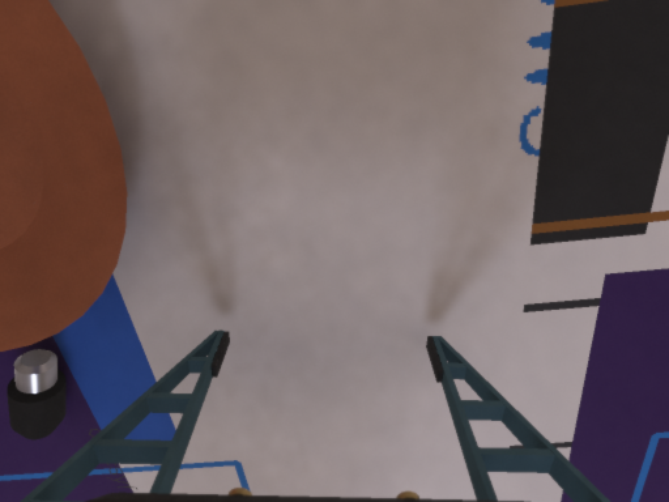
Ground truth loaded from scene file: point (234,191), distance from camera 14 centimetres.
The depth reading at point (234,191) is 14 centimetres.
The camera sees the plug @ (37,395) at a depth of 16.3 centimetres.
